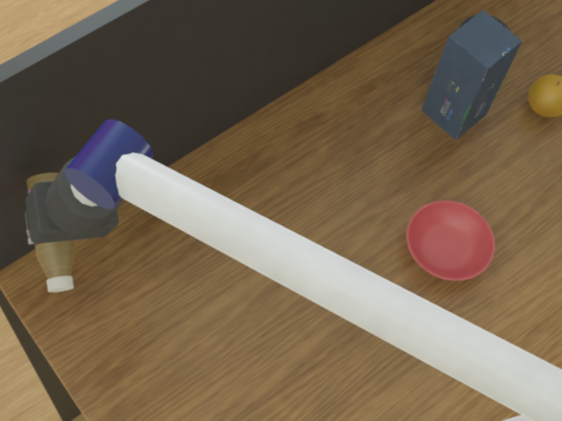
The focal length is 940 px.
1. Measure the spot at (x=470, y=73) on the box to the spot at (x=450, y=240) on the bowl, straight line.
0.24 meters or so.
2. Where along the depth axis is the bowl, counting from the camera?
1.33 meters or so.
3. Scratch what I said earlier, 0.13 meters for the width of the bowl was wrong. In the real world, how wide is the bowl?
Somewhere near 0.12 meters.
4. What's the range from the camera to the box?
It's about 1.29 meters away.
